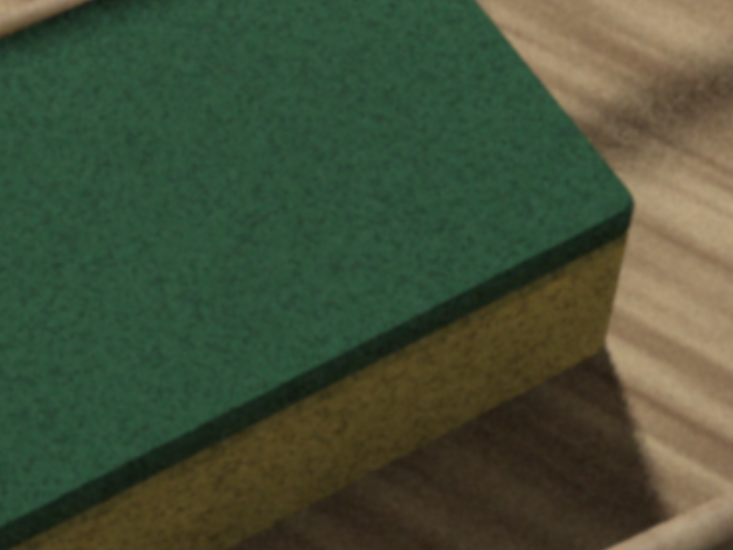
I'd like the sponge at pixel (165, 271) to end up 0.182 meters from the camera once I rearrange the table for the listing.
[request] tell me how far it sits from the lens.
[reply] Around 0.245 meters
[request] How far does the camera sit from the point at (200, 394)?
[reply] Around 0.235 meters
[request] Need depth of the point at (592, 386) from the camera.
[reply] Around 0.281 meters
